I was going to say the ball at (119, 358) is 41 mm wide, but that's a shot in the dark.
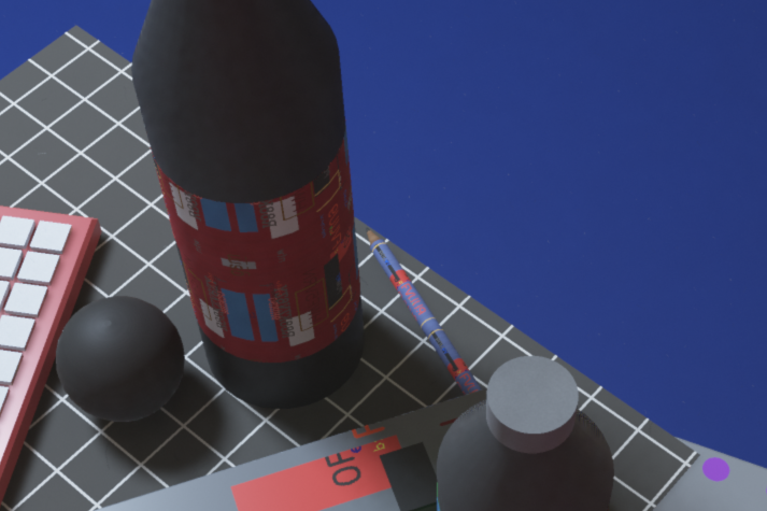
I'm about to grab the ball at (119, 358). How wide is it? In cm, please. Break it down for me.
Depth ≈ 62.0 cm
Edges: (56, 358), (184, 358)
Size in pixels = 184 - 56 = 128 px
Focal length ≈ 1400 px
Real size = depth · size in pixels / focal length = 62.0 · 128 / 1400 = 5.7 cm
